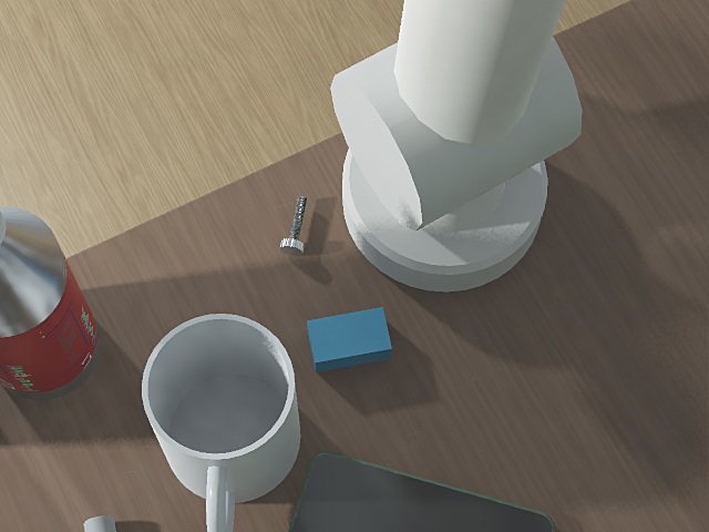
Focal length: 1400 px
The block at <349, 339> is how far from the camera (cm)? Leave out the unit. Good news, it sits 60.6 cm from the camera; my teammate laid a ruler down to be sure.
60.6

